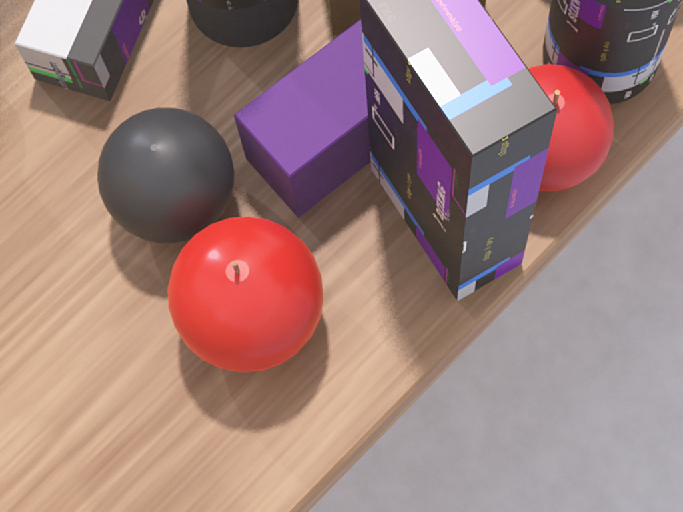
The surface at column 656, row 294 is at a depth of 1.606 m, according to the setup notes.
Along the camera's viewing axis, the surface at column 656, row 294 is 1.606 m out.
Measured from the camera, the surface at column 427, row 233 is 0.651 m away.
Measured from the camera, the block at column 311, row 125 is 0.649 m away.
